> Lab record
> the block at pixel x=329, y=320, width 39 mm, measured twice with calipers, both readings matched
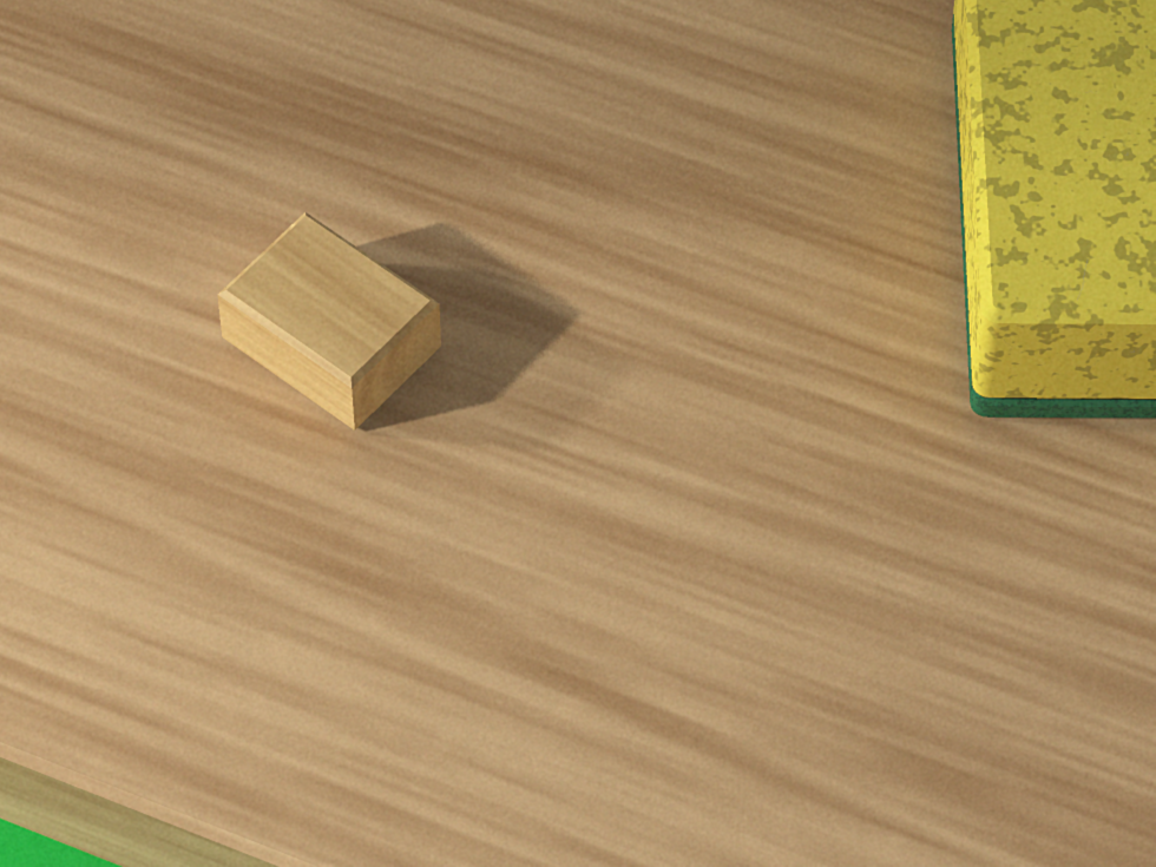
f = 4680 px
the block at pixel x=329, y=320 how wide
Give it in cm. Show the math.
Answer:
Actual size = 3.9 cm (your figure)
There's nothing to calculate: the width is 3.9 cm.
